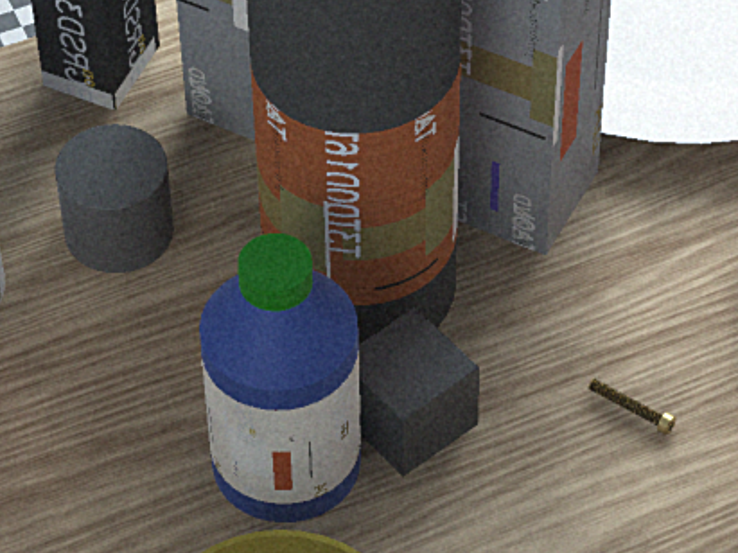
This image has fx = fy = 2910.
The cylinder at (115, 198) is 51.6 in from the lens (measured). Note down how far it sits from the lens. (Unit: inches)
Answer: 51.6
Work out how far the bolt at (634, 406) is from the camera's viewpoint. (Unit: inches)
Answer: 50.6
